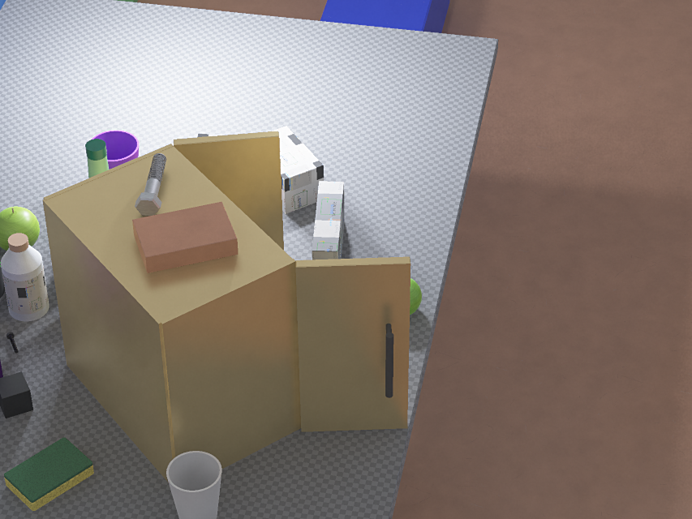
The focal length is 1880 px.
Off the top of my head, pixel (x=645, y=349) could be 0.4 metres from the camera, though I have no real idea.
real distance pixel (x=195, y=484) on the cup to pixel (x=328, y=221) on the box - 0.5 metres
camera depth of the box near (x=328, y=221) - 3 metres
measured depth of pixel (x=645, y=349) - 3.8 metres
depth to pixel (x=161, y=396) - 2.5 metres
